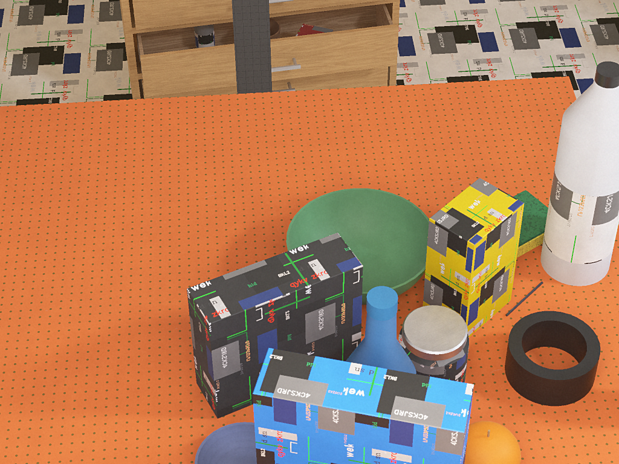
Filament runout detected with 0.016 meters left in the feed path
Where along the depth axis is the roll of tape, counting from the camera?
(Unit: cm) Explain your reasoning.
True size ≈ 10.5 cm
Opposite edges: (506, 352), (597, 365)
Size in pixels = √((597 − 506)² + (365 − 352)²) = 92 px
Focal length ≈ 1370 px
Depth = focal length × true size / size in pixels = 1370 × 10.5 / 92 = 156.4 cm
